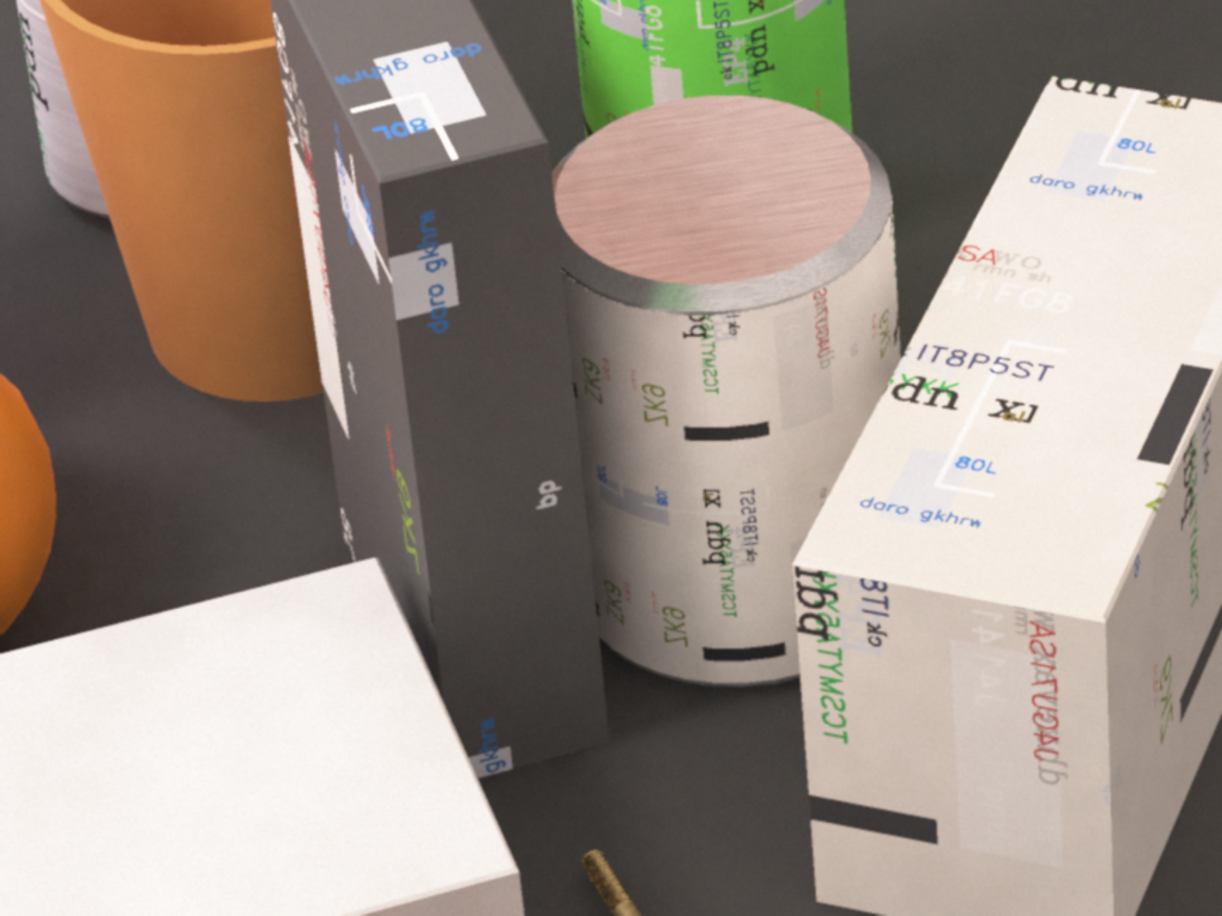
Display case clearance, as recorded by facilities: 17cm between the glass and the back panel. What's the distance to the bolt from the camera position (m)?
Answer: 1.176
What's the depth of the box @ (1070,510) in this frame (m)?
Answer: 1.129
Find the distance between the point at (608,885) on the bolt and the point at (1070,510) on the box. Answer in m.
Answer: 0.131
